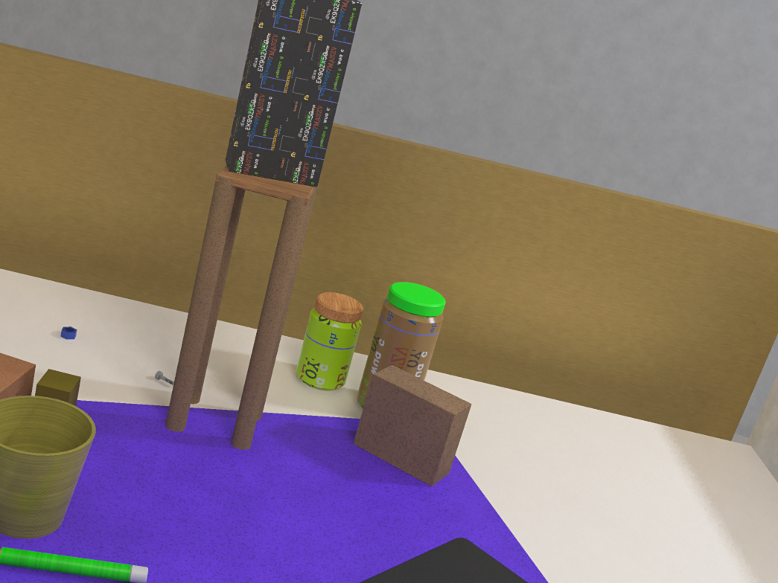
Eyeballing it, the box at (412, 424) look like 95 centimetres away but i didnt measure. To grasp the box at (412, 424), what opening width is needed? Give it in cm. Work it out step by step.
Distance from the camera ≈ 103.8 cm
Endpoints: (365, 402), (457, 447)
Apparent size = √((457 − 365)² + (447 − 402)²) = 102 px
Focal length ≈ 1010 px
True size = distance from the camera × apparent size / focal length = 103.8 × 102 / 1010 = 10.5 cm
